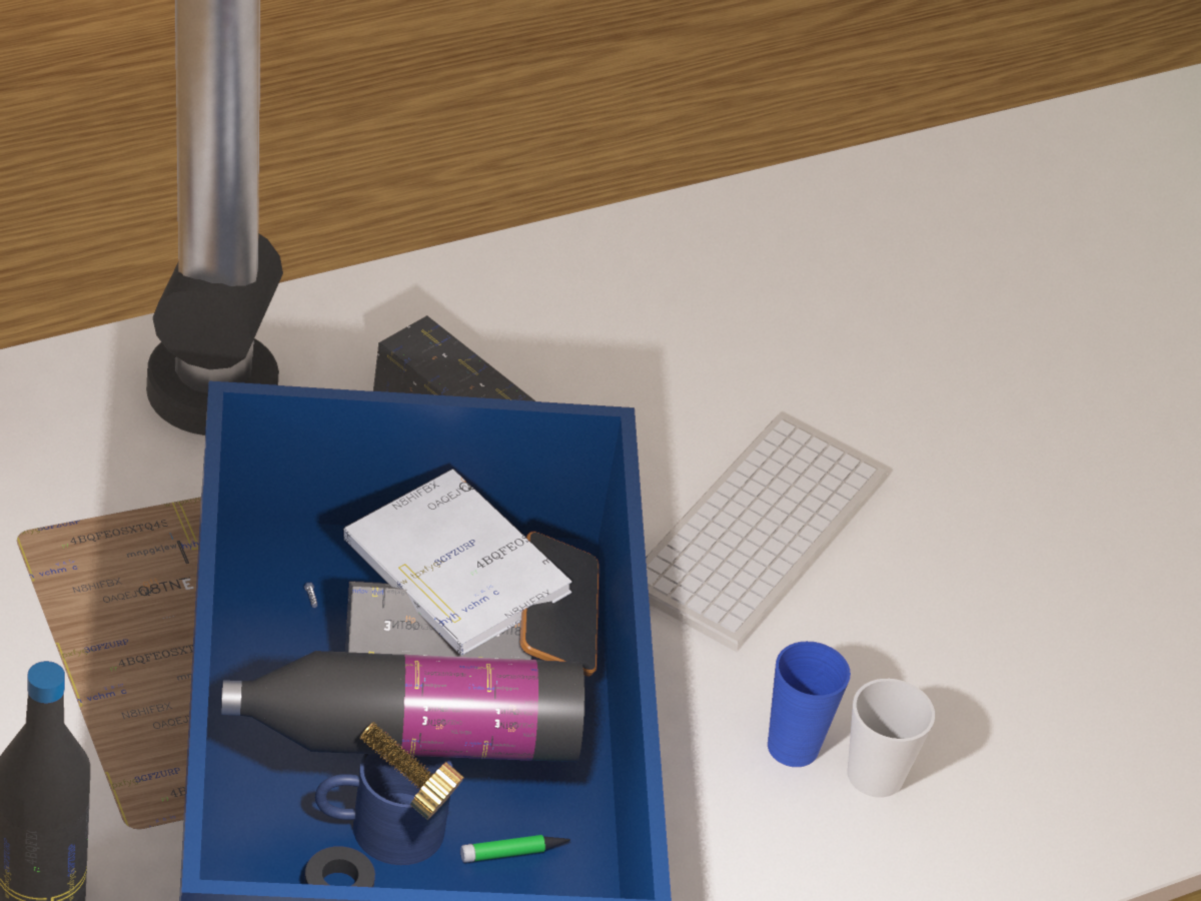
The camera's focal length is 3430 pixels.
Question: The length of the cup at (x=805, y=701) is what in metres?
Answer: 0.12 metres

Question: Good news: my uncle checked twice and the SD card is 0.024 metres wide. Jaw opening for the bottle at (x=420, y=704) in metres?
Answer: 0.08 metres

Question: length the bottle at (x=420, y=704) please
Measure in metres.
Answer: 0.31 metres

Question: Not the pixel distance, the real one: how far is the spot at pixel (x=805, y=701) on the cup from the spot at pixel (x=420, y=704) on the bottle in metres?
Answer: 0.37 metres

